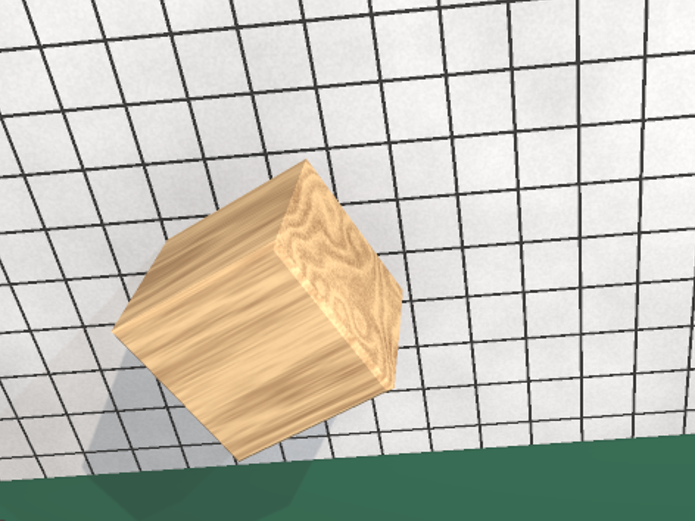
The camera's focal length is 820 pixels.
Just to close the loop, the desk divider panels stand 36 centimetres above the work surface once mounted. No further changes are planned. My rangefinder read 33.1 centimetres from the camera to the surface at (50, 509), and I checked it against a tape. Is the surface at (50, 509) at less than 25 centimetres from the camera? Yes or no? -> no
